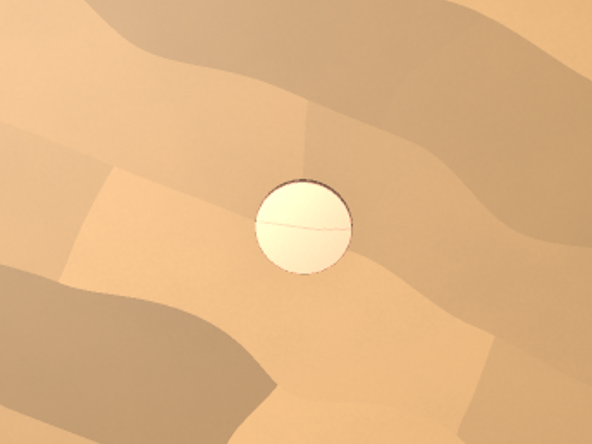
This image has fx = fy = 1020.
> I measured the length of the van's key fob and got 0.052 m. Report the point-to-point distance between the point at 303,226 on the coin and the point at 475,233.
About 0.034 m apart.
